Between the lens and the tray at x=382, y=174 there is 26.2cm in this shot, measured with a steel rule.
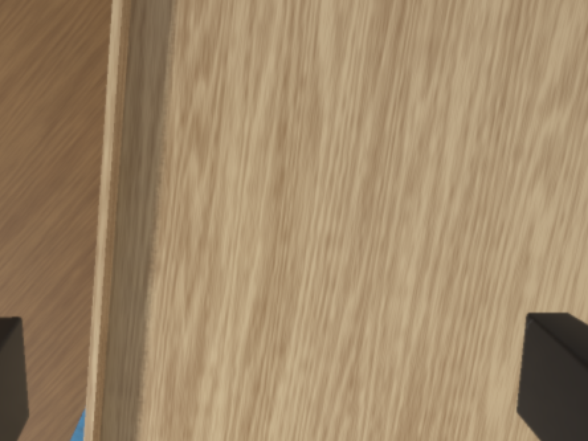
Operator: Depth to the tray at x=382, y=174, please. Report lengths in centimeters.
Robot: Based on your figure, 26.2cm.
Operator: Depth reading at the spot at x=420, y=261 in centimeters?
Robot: 27.1cm.
